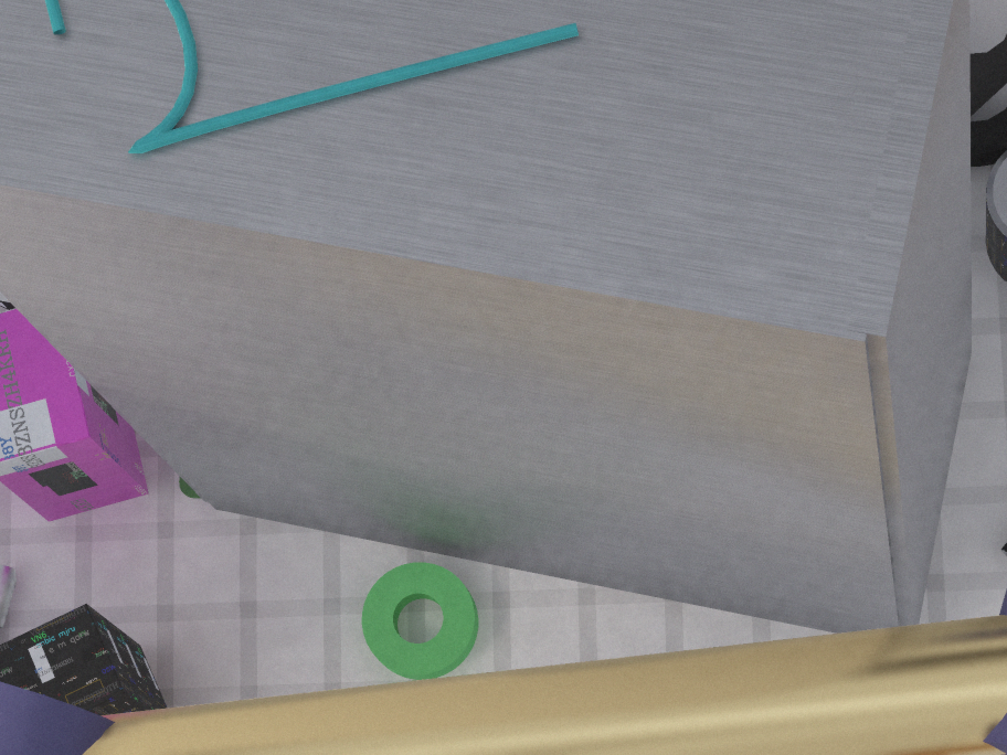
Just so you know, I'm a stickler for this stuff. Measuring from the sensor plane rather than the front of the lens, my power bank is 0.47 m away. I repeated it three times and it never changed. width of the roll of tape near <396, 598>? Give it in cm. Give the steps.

Distance ≈ 228.8 cm
Edge pixels: (378, 579), (461, 662)
Apparent span = sqrt((461 - 378)^2 + (662 - 579)^2) = 117 px
Focal length ≈ 3640 px
Actual span = distance * apparent span / focal length = 228.8 * 117 / 3640 = 7.4 cm
